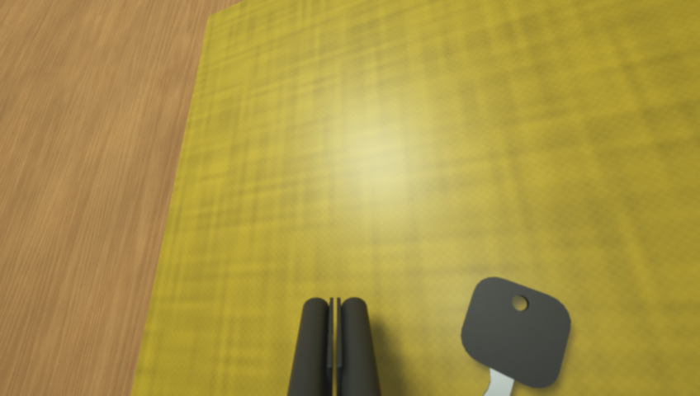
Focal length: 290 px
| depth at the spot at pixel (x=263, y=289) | 4.4 in |
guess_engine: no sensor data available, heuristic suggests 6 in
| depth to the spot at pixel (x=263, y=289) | 4.4 in |
